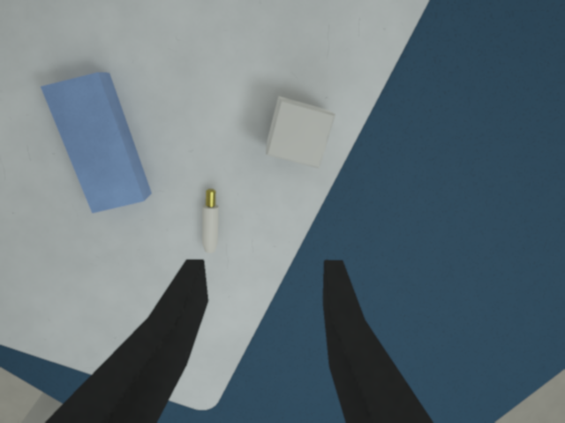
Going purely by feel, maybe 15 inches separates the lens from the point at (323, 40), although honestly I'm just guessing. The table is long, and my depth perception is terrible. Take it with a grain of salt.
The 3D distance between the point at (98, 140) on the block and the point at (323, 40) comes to 7 inches.
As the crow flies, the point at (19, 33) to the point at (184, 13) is 4.6 inches.
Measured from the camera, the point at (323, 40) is 11.4 inches away.
